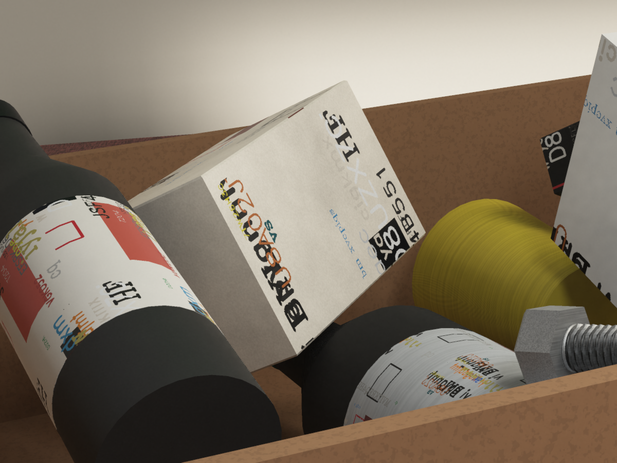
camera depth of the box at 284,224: 64 cm
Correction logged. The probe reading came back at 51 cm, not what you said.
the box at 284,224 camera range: 51 cm
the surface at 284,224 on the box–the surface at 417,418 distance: 19 cm
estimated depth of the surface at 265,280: 49 cm
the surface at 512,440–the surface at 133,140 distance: 383 cm
